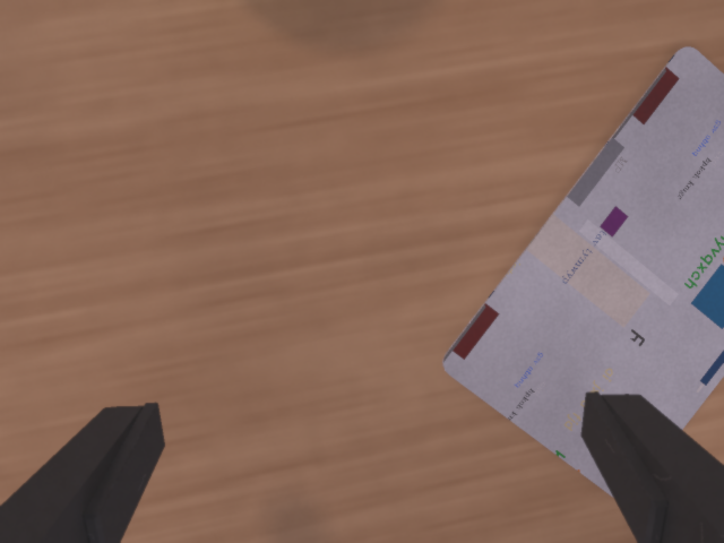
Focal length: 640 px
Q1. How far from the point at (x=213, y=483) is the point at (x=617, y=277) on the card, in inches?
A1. 3.8

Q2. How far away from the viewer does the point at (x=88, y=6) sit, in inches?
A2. 4.8

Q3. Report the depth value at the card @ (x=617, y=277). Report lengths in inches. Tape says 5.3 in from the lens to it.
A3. 5.3

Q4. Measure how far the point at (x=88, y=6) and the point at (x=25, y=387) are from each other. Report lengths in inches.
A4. 2.9

